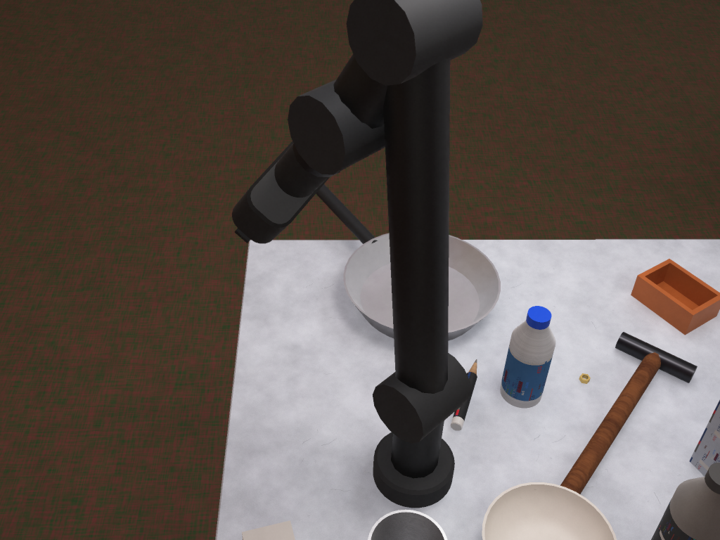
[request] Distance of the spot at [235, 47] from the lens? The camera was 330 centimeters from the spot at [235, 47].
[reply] Depth: 330 centimeters.
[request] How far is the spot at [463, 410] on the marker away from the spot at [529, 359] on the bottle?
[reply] Straight line: 11.2 centimeters.
